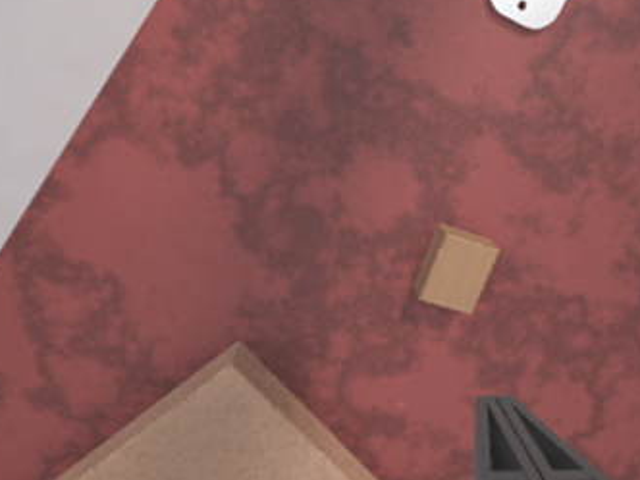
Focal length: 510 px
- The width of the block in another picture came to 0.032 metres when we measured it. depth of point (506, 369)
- That's 0.236 metres.
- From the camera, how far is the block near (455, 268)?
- About 0.204 metres from the camera.
